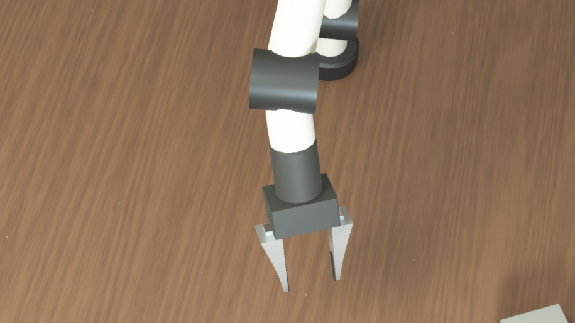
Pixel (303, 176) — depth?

1.39 m

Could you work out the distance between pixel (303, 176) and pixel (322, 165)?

0.34 m

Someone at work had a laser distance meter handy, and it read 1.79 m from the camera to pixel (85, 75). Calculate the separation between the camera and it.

1.79 m

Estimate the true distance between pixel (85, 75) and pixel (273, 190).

0.46 m

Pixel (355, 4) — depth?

1.72 m

